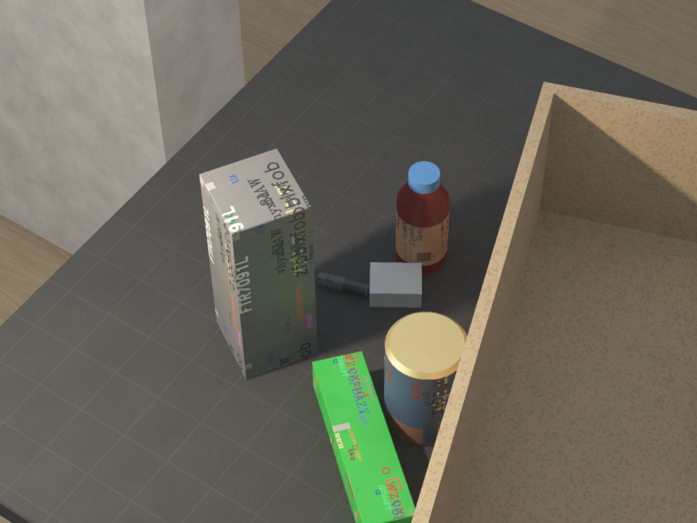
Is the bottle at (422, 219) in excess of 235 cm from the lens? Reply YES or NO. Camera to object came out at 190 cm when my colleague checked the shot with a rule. NO.
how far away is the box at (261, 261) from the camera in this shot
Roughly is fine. 174 cm.
